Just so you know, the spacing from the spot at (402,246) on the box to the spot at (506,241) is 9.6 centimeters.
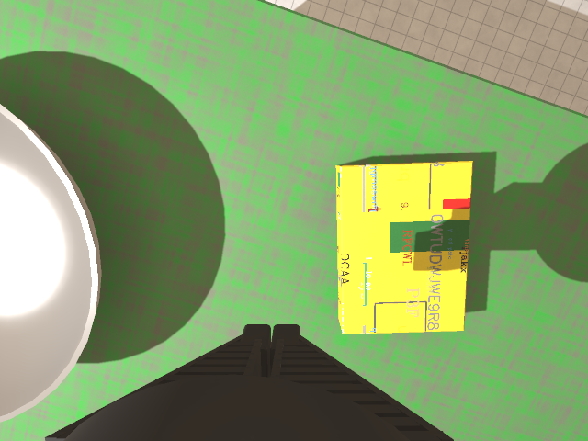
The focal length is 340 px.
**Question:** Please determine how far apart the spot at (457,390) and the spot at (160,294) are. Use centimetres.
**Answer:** About 27.1 centimeters.

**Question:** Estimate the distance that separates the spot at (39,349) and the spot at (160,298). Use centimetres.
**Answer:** About 9.5 centimeters.

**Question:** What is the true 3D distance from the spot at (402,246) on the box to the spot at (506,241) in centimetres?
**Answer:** 9.6 centimeters.

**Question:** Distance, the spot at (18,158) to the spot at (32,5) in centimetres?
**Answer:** About 11.2 centimeters.

